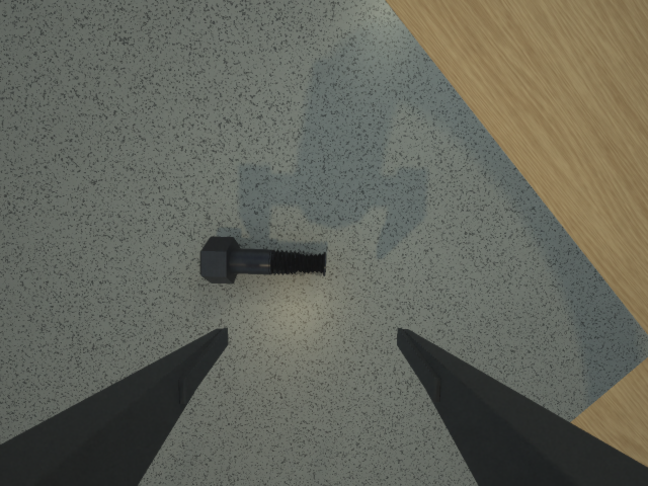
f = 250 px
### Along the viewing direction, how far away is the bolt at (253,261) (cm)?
about 17.9 centimeters

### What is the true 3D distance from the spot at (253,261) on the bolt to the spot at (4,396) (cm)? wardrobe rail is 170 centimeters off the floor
about 24.6 centimeters

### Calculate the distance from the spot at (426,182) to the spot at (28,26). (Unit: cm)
about 32 centimeters

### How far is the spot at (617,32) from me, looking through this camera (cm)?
about 100 centimeters

